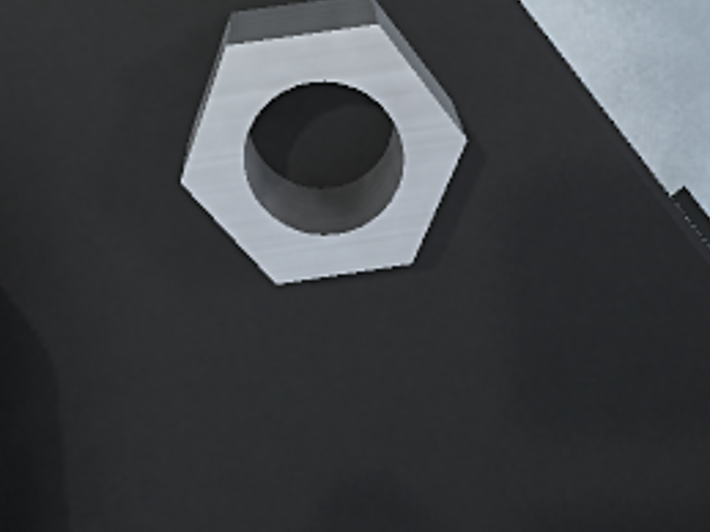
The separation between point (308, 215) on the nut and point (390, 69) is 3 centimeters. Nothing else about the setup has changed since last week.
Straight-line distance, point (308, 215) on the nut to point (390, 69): 3 centimeters.
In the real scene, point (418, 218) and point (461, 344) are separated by 4 centimeters, point to point.
